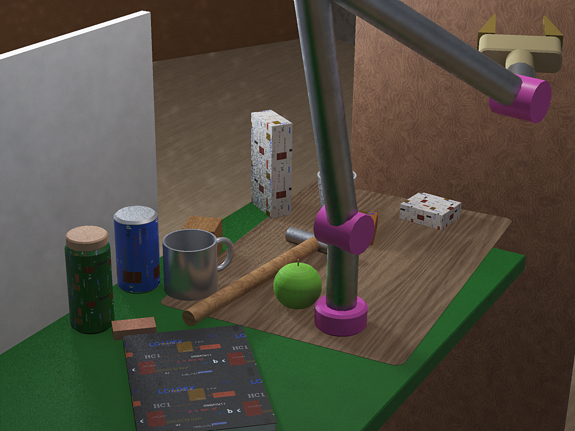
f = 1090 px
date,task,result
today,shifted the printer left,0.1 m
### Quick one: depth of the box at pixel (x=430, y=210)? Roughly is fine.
1.9 m

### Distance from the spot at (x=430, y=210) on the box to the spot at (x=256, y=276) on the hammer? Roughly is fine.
0.4 m

